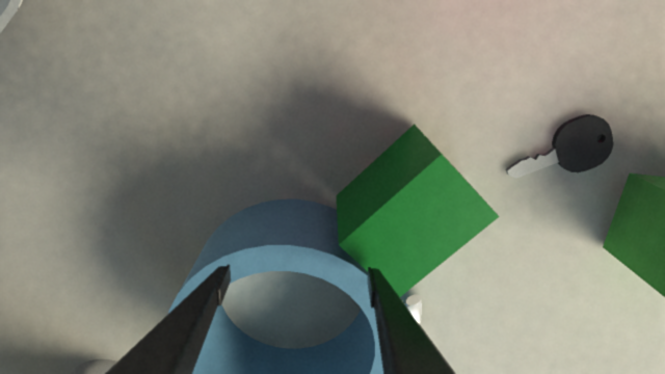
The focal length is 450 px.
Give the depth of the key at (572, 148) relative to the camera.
Roughly 20.5 centimetres.

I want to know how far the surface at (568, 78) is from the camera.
Roughly 19.8 centimetres.

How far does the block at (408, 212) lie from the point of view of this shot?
Roughly 16.2 centimetres.

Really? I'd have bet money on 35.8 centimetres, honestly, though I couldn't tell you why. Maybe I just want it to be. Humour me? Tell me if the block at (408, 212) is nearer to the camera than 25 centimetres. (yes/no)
Yes.

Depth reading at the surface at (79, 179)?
Roughly 21.1 centimetres.

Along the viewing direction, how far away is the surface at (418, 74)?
Roughly 19.6 centimetres.

